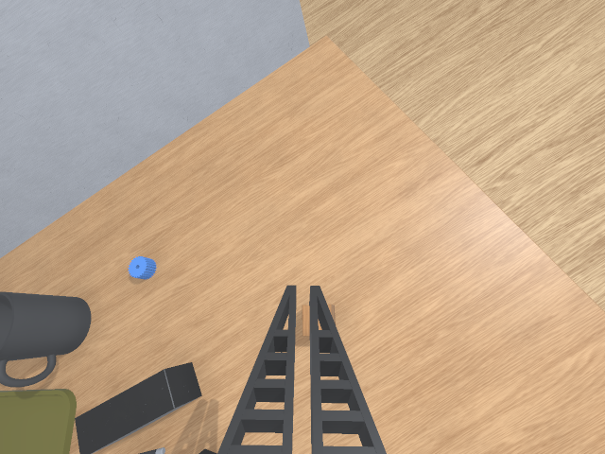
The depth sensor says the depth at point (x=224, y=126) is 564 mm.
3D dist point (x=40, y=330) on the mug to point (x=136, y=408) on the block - 197 mm.
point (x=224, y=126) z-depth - 564 mm.
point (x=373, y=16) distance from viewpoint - 1676 mm.
